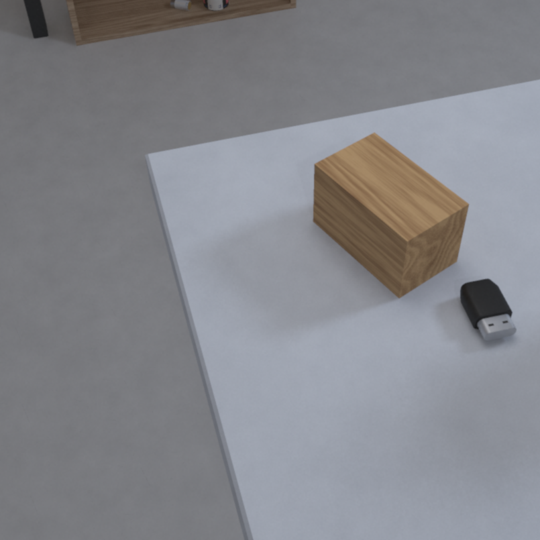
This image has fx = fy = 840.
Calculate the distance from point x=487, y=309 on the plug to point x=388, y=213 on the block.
0.072 meters
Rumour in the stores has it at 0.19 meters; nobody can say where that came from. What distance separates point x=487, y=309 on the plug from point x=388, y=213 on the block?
0.072 meters
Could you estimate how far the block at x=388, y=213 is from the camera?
0.442 meters
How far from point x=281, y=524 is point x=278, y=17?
2.049 meters
